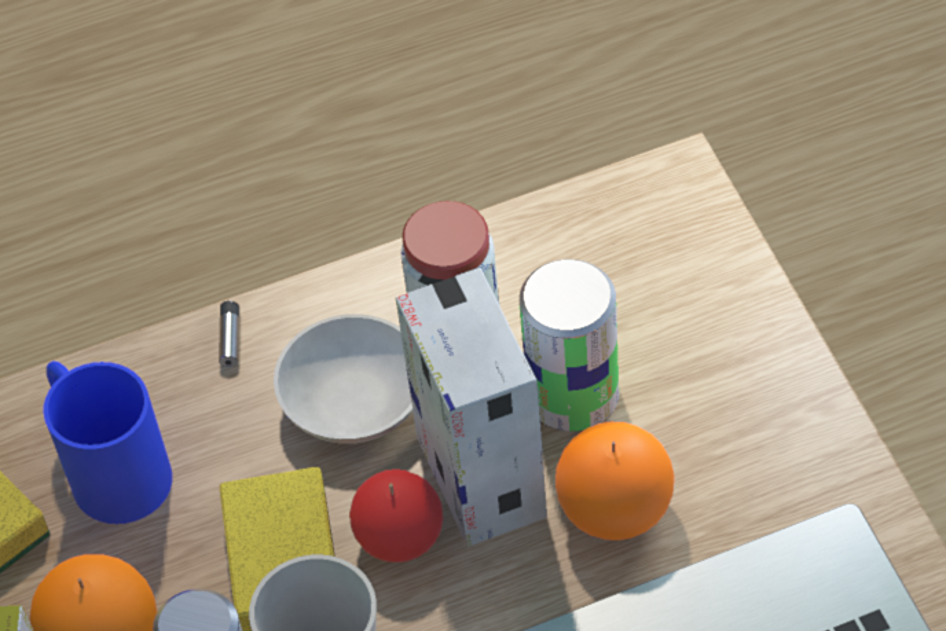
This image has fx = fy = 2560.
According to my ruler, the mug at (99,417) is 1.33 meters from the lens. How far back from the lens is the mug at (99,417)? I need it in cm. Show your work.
Distance from the camera = 133.0 cm, as given
No estimate is needed, so the answer is 133.0 cm.
